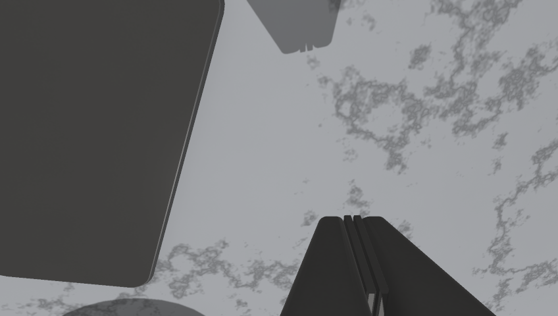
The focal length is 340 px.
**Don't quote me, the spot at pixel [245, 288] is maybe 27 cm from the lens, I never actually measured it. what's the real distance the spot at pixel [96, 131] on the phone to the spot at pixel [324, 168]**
10.2 cm.

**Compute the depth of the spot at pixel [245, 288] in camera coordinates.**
20.3 cm.

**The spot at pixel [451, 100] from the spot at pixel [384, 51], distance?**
4.6 cm.

